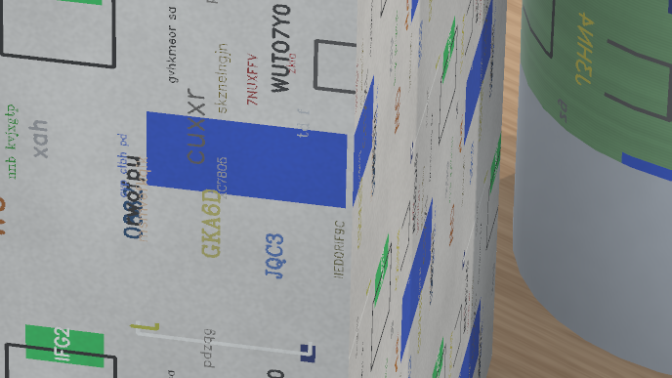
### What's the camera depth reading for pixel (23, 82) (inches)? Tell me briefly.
Approximately 29.7 inches.

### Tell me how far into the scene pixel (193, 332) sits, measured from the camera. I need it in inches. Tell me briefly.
That's 30.5 inches.

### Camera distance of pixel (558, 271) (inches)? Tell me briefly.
Maybe 38 inches.

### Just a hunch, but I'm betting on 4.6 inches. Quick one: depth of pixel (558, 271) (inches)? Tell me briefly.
Maybe 38 inches.

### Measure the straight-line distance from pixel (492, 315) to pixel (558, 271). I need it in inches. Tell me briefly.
Looks like 0.7 inches.

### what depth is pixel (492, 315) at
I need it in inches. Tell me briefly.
37.5 inches from the camera.

